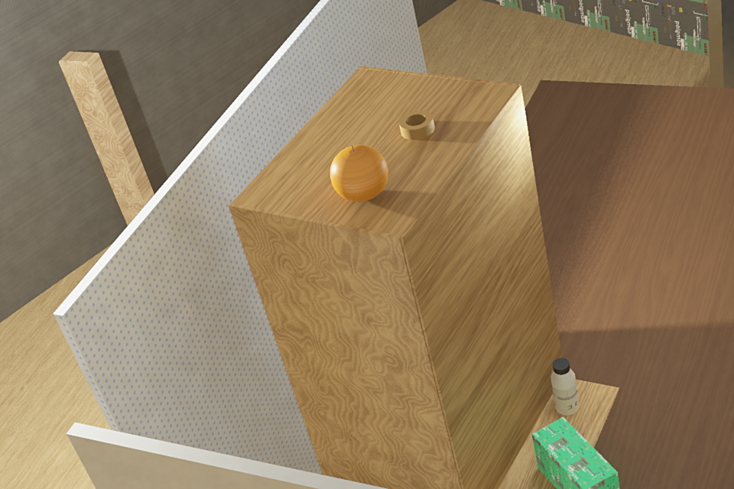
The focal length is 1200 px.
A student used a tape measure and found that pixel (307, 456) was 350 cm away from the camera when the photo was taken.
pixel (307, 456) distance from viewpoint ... 350 cm.
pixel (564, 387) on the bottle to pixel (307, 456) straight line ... 110 cm.
